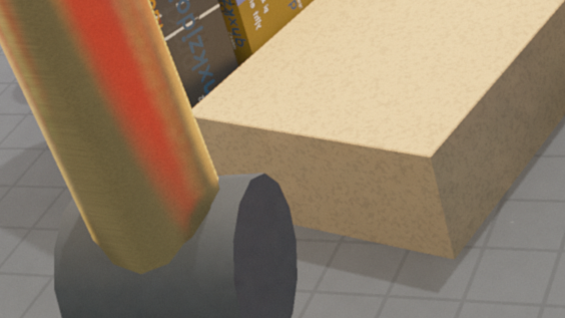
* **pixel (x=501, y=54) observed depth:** 83.5 cm
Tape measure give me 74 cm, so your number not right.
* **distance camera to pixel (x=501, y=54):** 74 cm
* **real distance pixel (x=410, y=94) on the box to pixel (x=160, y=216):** 24.9 cm
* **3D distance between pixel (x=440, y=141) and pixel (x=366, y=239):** 9.1 cm
